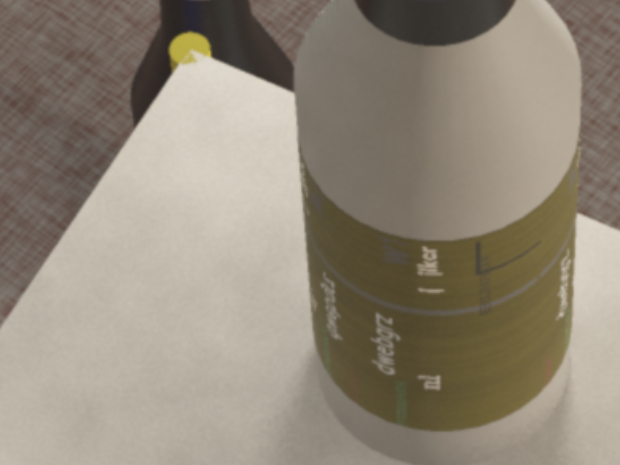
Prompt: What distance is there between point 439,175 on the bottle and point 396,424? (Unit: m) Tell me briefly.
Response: 0.089 m or so.

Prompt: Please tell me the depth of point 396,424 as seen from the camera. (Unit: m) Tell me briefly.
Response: Around 0.693 m.

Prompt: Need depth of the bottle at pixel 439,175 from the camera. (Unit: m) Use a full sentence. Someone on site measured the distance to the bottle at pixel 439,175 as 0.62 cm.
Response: Roughly 0.618 m. The 0.62 cm figure must have the wrong number or unit.

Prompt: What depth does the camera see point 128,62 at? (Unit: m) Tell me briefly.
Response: Depth: 1.415 m.

